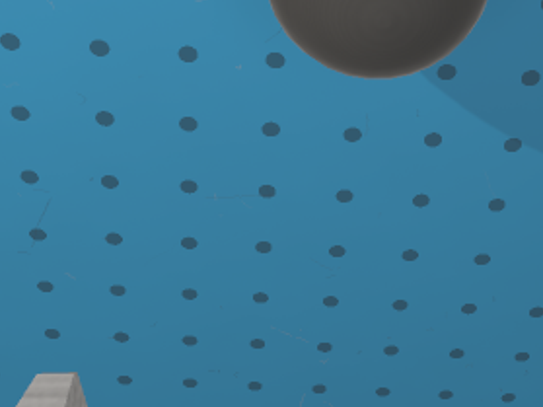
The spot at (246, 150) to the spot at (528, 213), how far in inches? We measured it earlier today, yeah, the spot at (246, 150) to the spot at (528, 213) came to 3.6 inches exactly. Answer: 3.6 inches
